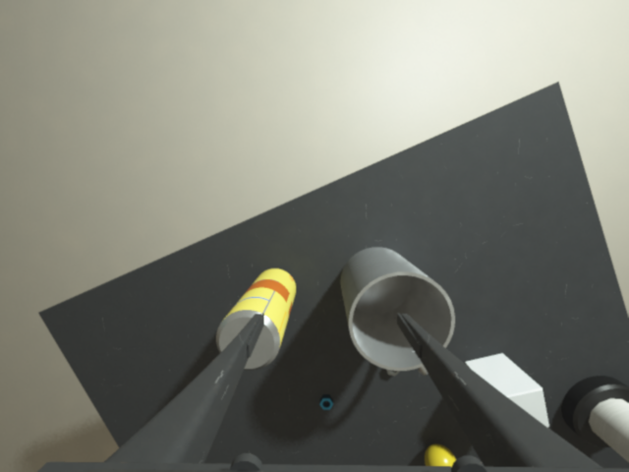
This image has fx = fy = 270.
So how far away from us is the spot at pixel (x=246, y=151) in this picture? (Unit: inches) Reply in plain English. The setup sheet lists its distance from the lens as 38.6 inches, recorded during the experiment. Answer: 38.6 inches, as you mentioned.
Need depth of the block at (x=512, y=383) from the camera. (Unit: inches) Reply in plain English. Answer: 11.1 inches.
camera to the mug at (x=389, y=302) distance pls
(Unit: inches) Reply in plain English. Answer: 12.6 inches.
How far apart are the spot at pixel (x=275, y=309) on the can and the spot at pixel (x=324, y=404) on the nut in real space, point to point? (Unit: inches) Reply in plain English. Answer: I get 8.1 inches.
